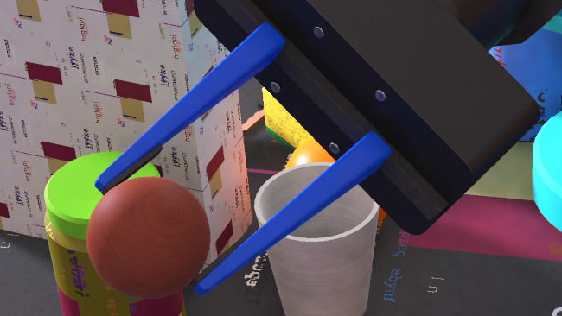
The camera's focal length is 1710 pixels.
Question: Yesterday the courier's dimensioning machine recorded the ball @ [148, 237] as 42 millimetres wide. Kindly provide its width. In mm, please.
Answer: 42 millimetres

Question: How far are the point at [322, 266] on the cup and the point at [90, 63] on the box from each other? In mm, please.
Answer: 178 millimetres

